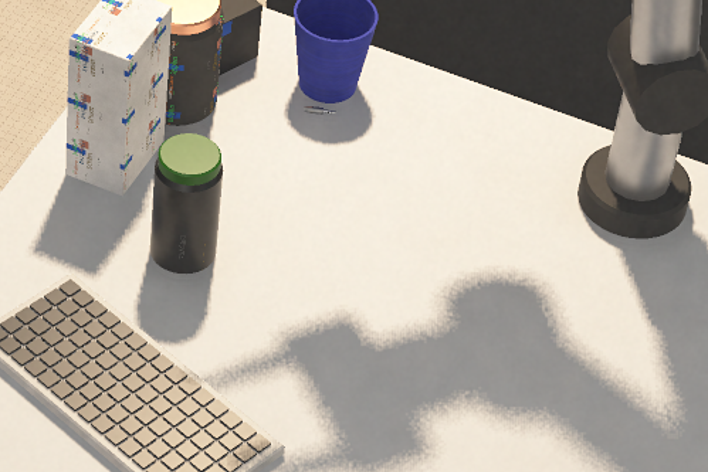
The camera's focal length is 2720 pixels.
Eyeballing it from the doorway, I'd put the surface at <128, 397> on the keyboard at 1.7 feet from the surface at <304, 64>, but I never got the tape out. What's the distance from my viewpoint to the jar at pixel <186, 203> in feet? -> roughly 8.7 feet
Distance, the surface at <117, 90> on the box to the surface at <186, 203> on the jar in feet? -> roughly 0.5 feet
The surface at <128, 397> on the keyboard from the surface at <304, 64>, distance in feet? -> roughly 1.6 feet
